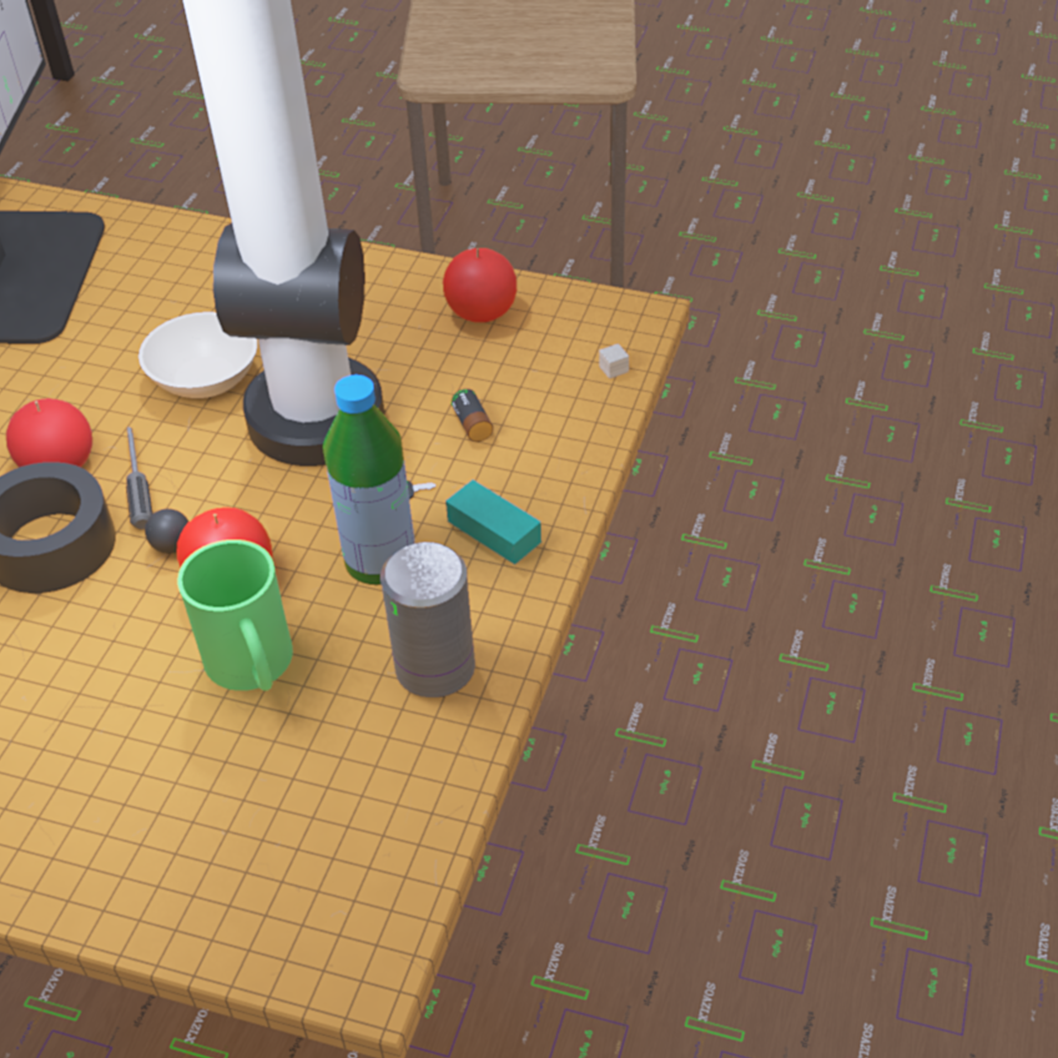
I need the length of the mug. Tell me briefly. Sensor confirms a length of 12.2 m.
It looks closer to 12.2 cm, so I'd double-check that 12.2 m.
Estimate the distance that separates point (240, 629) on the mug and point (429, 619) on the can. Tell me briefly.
About 15.3 cm.
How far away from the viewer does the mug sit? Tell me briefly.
I'd say 116.2 cm.
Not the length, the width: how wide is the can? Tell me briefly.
Maybe 6.3 cm.
